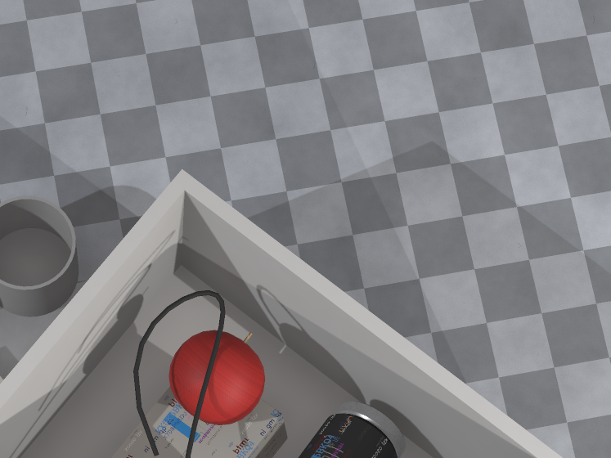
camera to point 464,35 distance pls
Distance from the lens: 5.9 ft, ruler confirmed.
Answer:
5.9 ft
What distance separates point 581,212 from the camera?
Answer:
roughly 5.8 ft
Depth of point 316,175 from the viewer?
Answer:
roughly 5.8 ft
